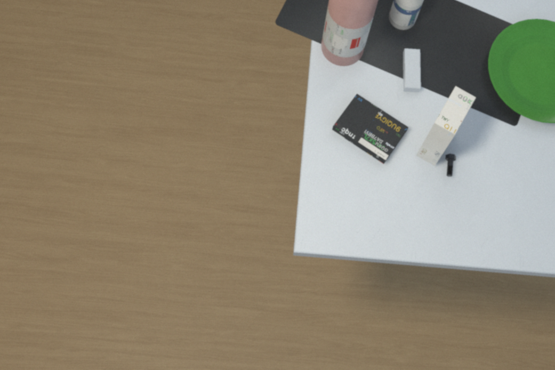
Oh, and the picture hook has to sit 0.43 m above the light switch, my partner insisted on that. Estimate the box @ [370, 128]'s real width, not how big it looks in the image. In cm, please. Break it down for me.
Depth ≈ 158.8 cm
Endpoints: (344, 111), (396, 145)
Span in the image = √((396 − 344)² + (145 − 111)²) = 62 px
Focal length ≈ 810 px
Physical span = depth × span in the image ÷ focal length = 158.8 × 62 ÷ 810 = 12.2 cm
